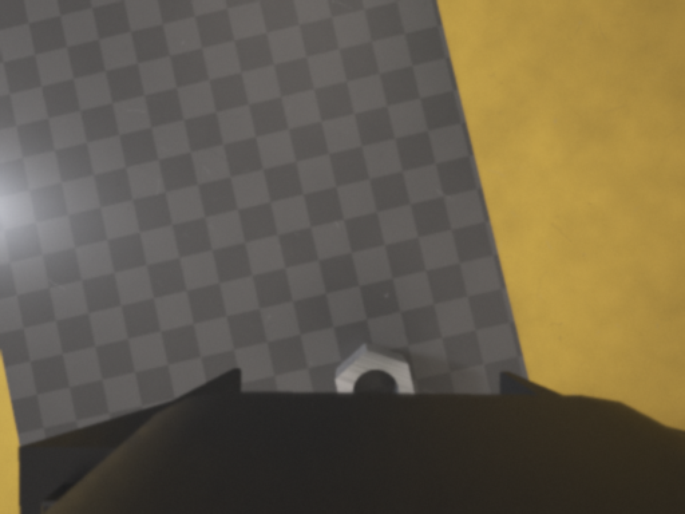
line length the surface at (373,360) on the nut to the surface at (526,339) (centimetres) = 9.1
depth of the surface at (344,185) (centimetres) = 21.5
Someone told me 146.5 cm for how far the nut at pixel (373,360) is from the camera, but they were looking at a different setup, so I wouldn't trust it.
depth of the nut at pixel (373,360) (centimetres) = 19.2
